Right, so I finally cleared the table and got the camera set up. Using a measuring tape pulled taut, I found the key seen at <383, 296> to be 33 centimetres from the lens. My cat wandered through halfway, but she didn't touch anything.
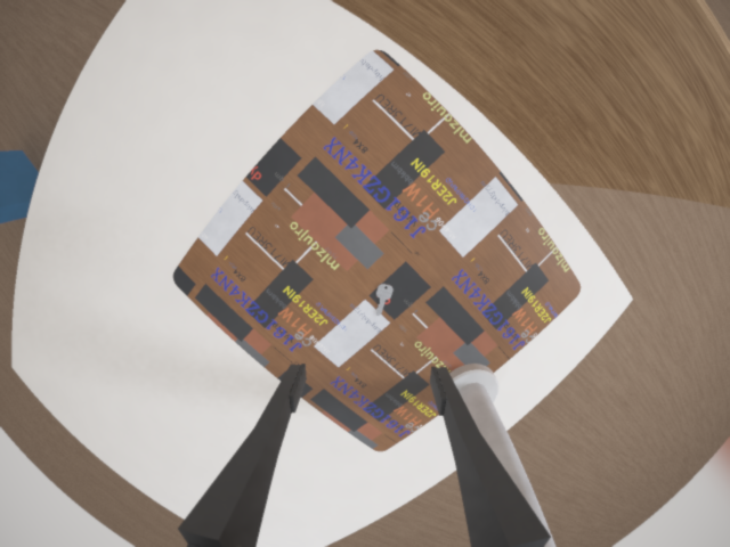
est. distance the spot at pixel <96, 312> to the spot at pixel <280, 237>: 30.3 centimetres
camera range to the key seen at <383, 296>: 33 centimetres
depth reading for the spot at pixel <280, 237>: 31.7 centimetres
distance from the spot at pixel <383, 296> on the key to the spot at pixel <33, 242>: 53.1 centimetres
